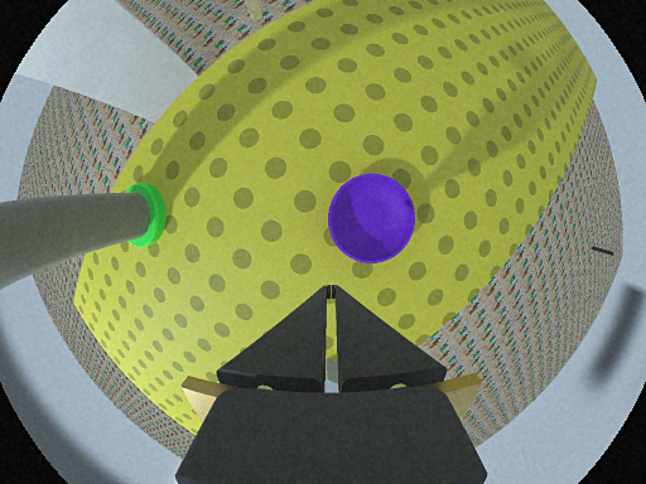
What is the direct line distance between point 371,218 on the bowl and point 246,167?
0.156 m
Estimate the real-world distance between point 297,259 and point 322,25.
0.326 m
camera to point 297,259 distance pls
0.253 m
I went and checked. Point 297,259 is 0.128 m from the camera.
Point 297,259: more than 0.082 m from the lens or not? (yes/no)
yes
